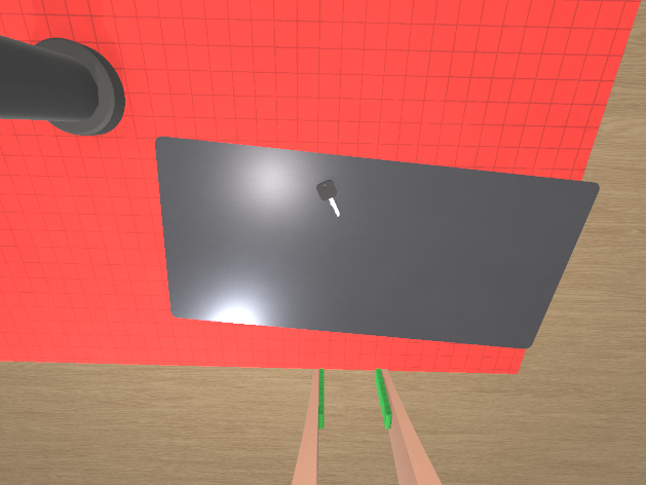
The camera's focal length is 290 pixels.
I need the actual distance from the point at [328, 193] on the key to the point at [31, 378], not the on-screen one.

1787mm.

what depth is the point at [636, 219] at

1038mm.

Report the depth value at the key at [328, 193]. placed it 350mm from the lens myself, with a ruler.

350mm.

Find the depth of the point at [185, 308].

413mm.

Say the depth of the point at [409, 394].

1348mm.

